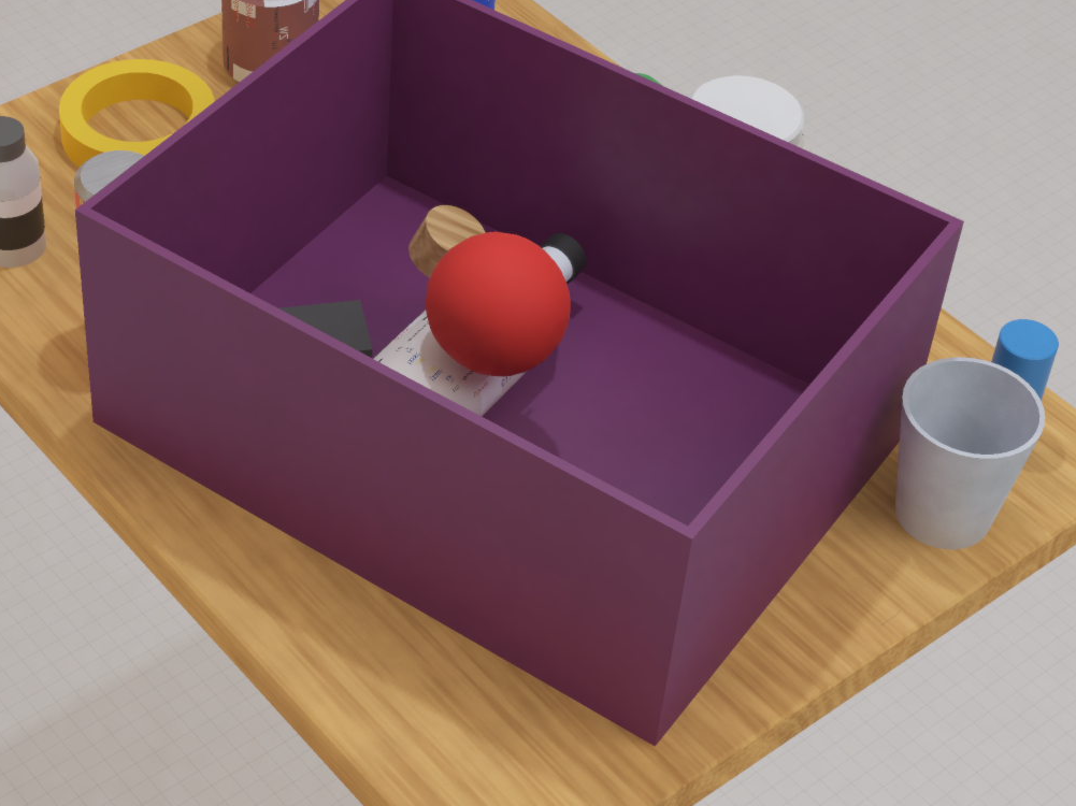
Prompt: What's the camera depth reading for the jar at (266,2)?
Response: around 1.62 m

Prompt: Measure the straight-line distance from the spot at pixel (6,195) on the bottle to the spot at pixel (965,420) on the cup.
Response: around 0.61 m

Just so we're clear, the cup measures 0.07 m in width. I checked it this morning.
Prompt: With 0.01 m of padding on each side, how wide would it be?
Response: 0.09 m

